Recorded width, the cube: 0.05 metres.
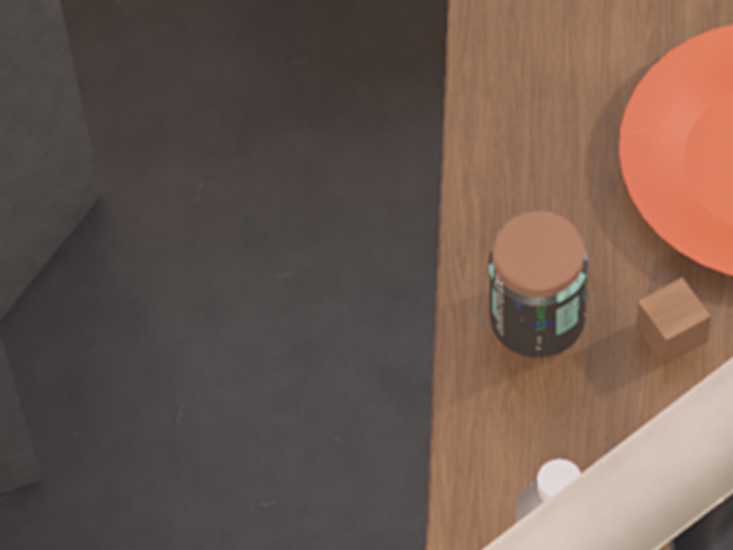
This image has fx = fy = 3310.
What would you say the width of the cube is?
0.05 metres
